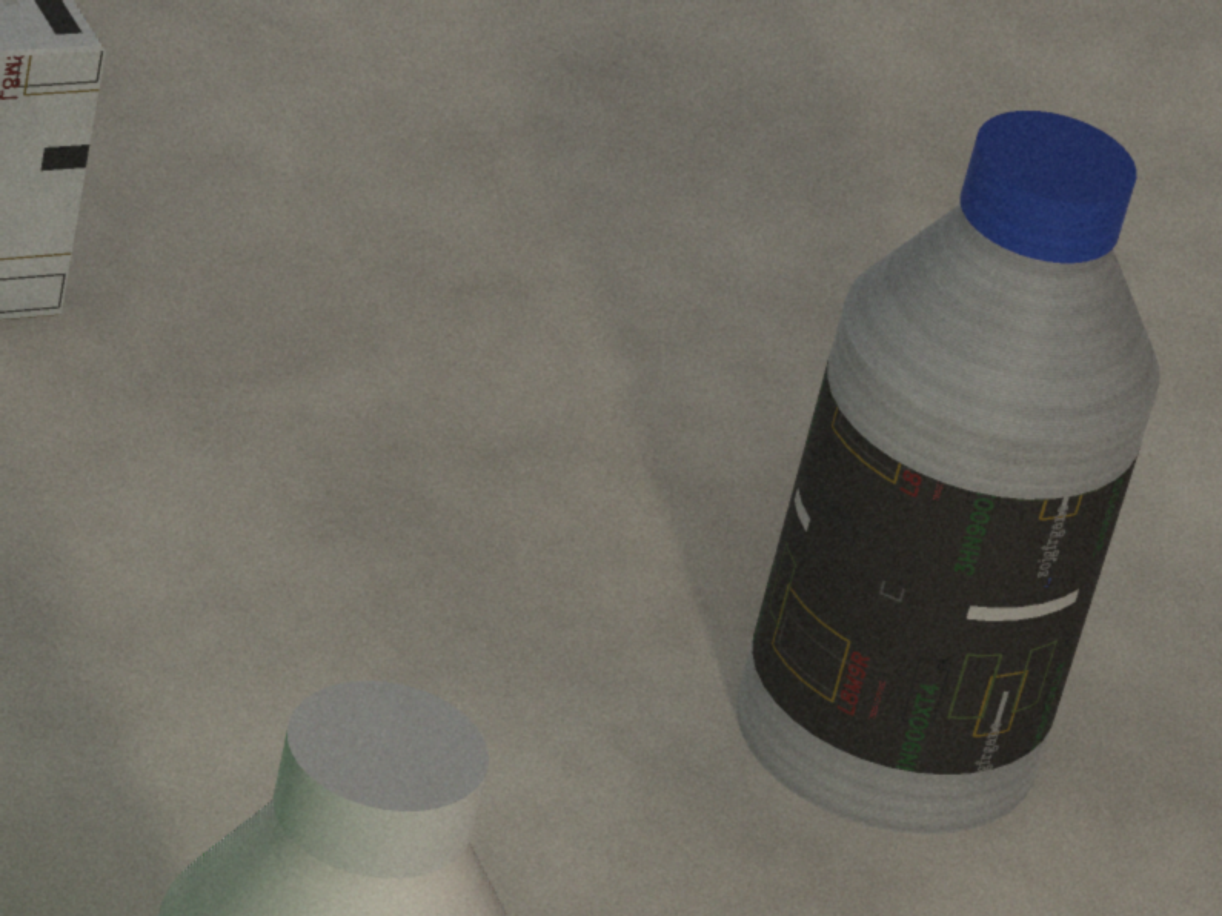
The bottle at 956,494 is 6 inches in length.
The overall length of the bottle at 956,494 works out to 6 inches.
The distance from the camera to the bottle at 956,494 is 41 inches.
